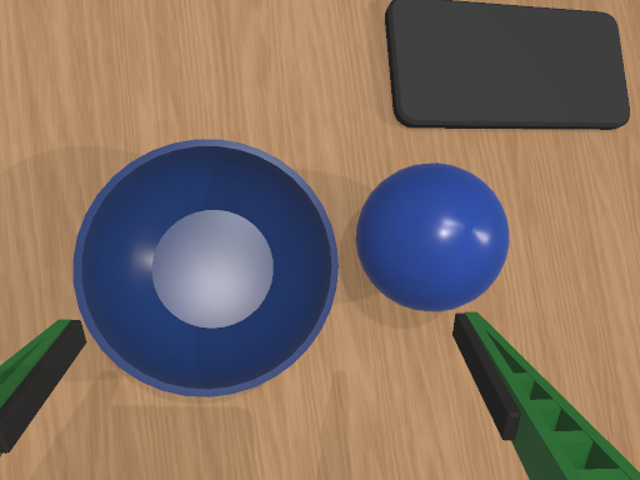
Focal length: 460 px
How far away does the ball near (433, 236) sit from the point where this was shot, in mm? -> Approx. 174 mm
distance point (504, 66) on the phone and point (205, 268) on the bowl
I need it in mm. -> Approx. 197 mm
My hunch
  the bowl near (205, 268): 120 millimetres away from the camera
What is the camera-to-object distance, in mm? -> Approx. 212 mm
